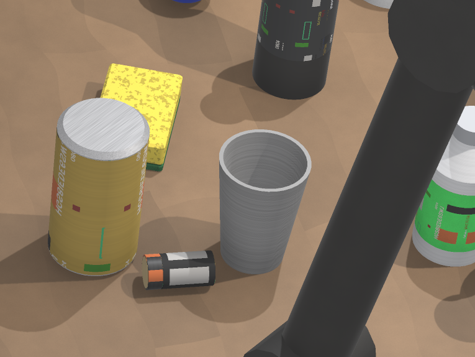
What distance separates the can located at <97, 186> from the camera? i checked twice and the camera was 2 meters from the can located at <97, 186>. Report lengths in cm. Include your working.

Depth = 200.0 cm (given)
Answer: 200.0 cm
